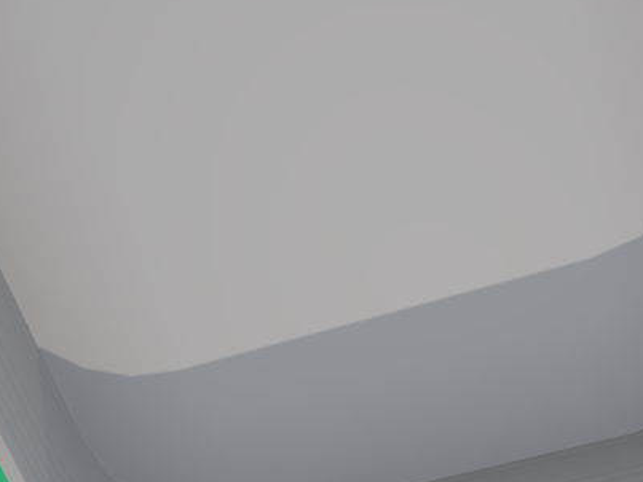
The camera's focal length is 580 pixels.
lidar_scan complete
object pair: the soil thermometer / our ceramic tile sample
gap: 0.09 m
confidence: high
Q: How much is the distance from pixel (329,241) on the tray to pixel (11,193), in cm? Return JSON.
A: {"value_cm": 8.2}
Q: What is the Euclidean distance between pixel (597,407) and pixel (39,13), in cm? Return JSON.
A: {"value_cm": 17.4}
